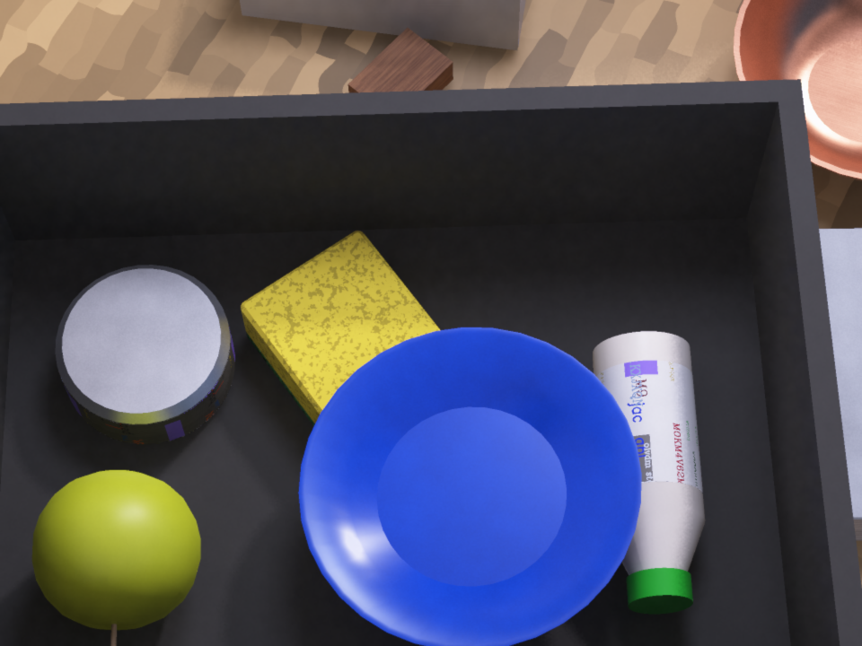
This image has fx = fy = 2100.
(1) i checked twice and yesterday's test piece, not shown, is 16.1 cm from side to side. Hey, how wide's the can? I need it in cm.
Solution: 8.4
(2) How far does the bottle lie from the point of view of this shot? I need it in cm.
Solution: 97.5
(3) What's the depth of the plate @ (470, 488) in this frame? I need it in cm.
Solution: 97.6
